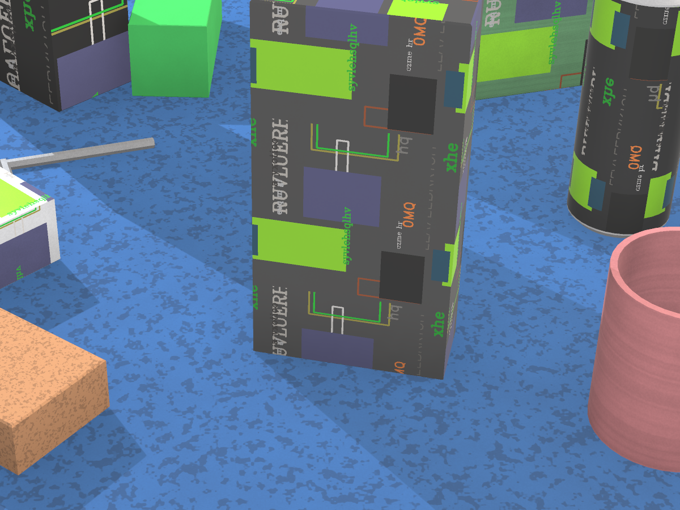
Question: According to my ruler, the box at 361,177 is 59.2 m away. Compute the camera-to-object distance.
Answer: I think there's been a mix-up: it looks like 59.2 cm, not 59.2 m.

